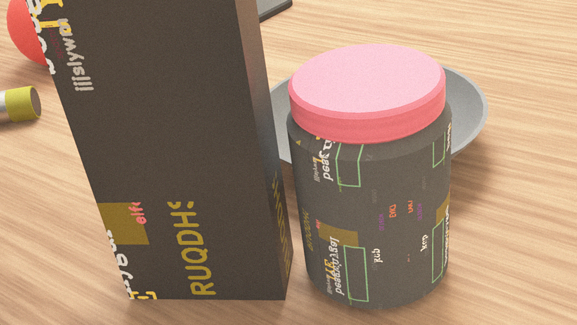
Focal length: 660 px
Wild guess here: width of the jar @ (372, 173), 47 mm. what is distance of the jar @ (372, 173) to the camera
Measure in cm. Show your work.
Real size ≈ 7.0 cm
Edge pixels: (293, 176), (450, 176)
Size in the image = 450 − 293 = 157 px
Distance = focal length × real size / size in the image = 660 × 7.0 / 157 = 29.4 cm
